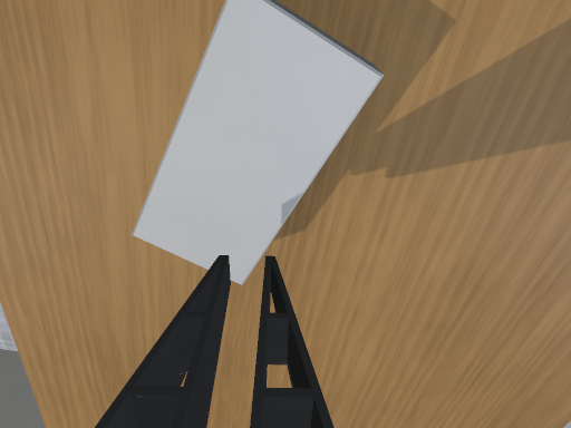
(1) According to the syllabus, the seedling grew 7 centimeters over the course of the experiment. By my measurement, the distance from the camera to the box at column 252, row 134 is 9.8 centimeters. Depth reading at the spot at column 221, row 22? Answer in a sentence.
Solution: It's 8.4 centimeters away.
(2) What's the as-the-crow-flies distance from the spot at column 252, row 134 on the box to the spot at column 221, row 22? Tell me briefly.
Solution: 2.8 centimeters
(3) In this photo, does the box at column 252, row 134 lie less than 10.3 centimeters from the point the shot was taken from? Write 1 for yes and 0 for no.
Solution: 1
